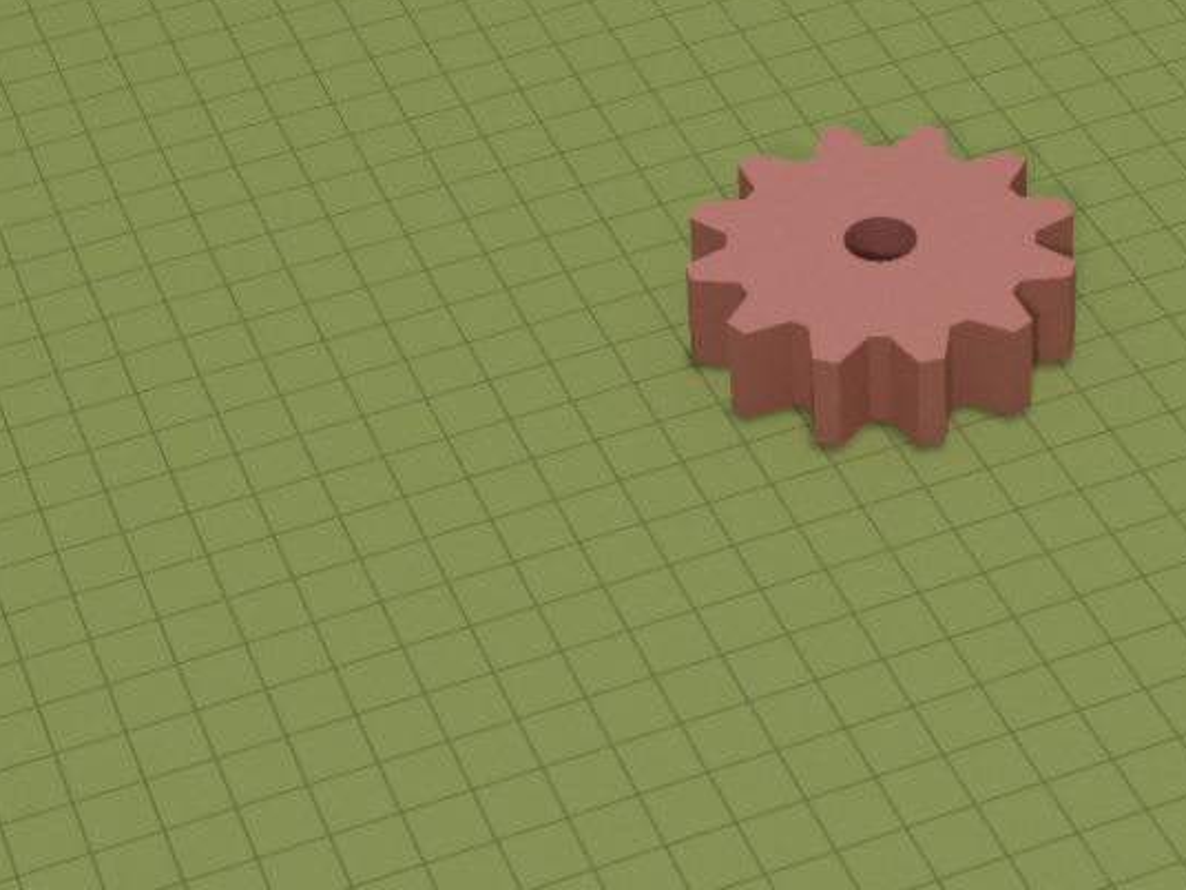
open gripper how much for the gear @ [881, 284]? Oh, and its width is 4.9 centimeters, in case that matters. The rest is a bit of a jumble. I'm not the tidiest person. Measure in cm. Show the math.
Physical size = 4.9 cm (your figure)
Answer: 4.9 cm
